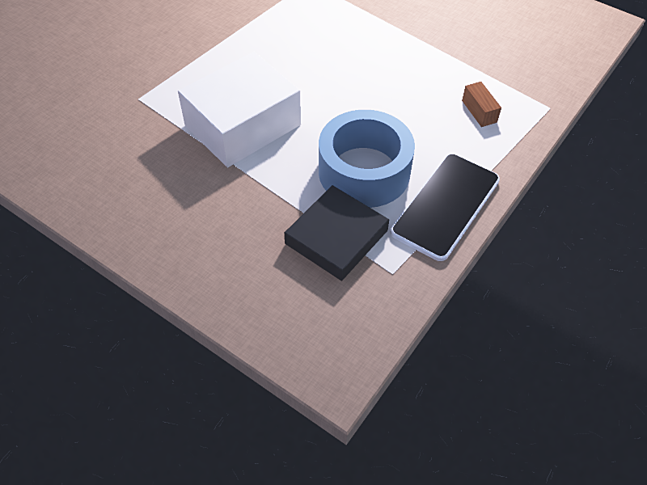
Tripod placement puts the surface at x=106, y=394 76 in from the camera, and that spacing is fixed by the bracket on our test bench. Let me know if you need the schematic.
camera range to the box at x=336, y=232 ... 35.1 in
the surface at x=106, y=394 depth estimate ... 76 in
